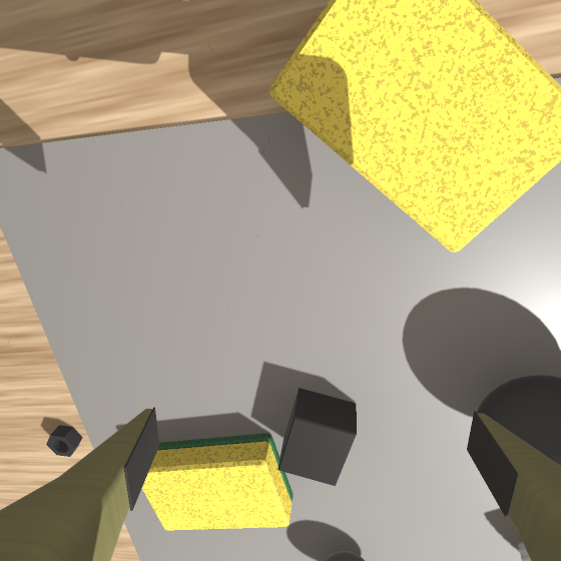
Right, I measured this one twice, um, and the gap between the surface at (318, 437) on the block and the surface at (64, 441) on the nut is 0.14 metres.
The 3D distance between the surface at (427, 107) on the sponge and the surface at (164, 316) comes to 0.131 metres.
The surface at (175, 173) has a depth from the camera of 0.153 metres.
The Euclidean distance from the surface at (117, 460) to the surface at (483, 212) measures 0.115 metres.
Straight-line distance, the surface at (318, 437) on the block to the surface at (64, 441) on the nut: 0.14 metres.
